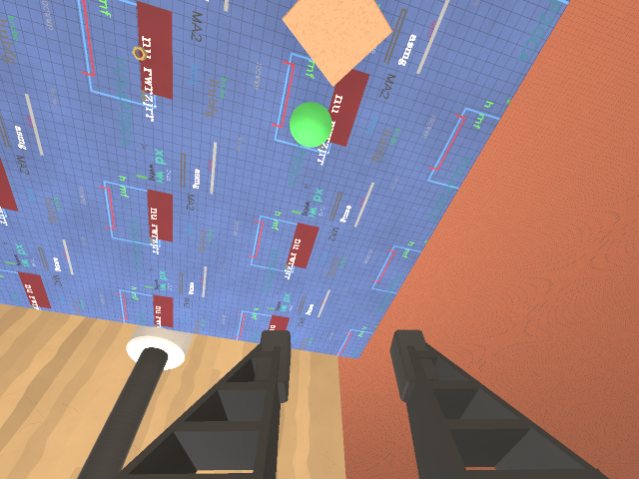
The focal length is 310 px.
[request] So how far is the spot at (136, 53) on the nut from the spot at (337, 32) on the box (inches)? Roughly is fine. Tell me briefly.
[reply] 7 inches or so.
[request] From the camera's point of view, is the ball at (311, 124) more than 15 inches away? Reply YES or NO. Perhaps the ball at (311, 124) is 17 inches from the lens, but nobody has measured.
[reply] NO
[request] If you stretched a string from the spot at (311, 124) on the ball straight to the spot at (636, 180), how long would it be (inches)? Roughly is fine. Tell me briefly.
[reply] Around 59 inches.
